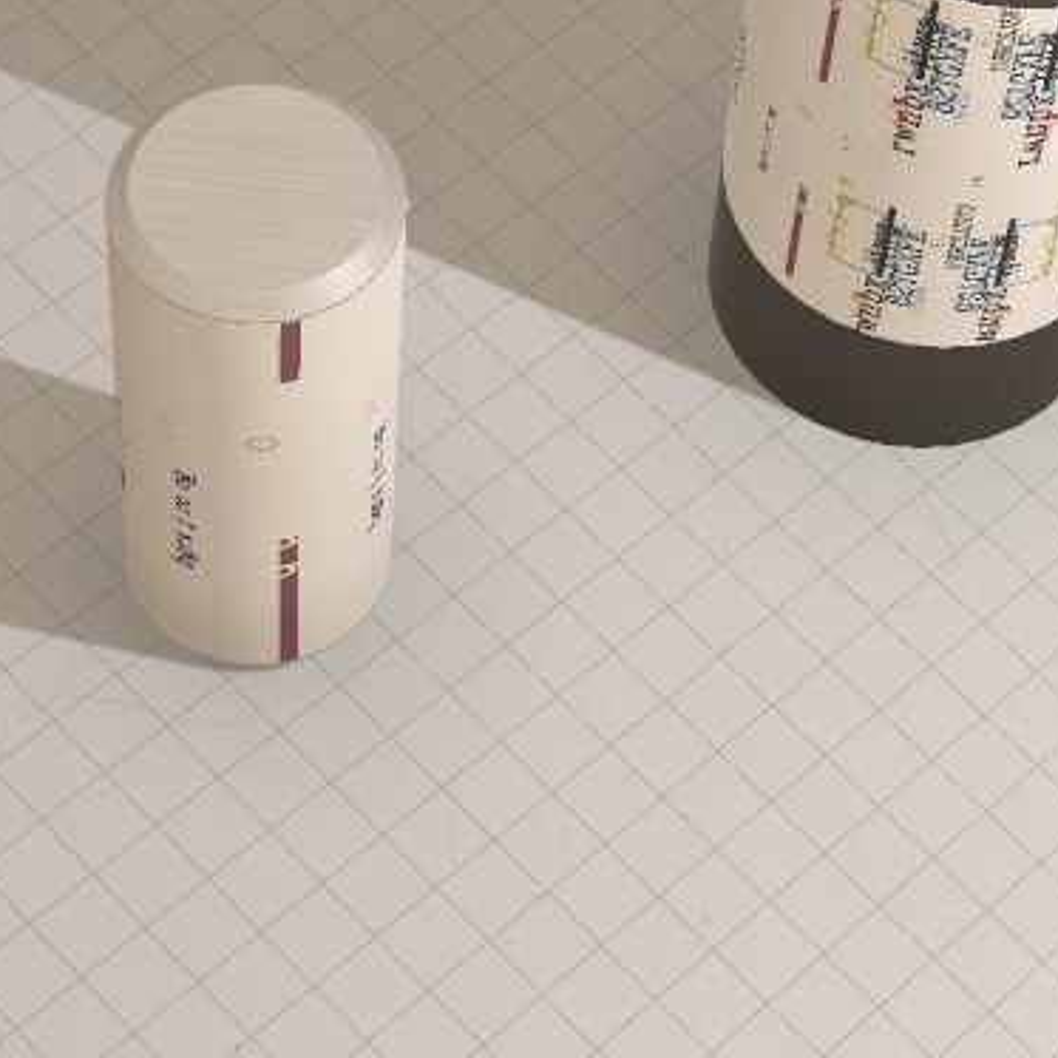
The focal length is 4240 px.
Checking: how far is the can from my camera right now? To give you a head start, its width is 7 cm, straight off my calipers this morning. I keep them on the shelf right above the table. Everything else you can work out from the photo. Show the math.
Physical size ≈ 7.0 cm (your figure)
Edge pixels: (114, 372), (398, 372)
Size in the image = 398 − 114 = 284 px
Depth = focal length × physical size / size in the image = 4240 × 7.0 / 284 = 104.5 cm
